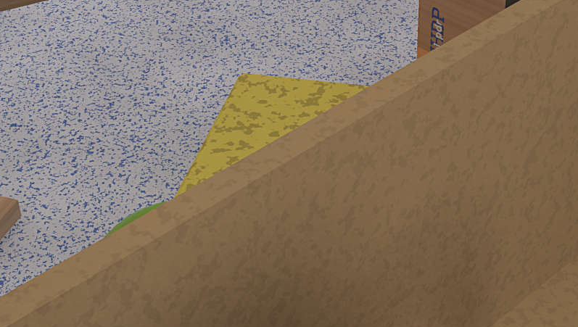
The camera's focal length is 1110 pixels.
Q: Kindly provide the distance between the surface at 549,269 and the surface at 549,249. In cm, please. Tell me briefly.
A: 1 cm
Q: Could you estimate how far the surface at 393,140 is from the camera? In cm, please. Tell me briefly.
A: Looks like 28.7 cm.
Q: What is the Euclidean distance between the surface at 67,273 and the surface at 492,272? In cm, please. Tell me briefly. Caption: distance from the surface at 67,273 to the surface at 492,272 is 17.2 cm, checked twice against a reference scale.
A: Using the given value, 17.2 cm.
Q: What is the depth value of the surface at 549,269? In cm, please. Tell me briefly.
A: 39.1 cm.
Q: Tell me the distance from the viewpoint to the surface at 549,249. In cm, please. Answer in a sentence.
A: The depth is 38.4 cm.
